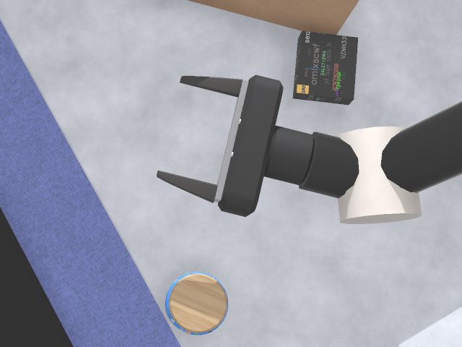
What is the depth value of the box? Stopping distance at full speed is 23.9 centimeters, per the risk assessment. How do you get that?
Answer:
Real size ≈ 7.2 cm
Opposite edges: (296, 65), (355, 70)
Size in pixels = √((355 - 296)² + (70 - 65)²) = 59 px
Focal length ≈ 710 px
Distance from the camera = focal length × real size / size in pixels = 710 × 7.2 / 59 = 86.6 cm
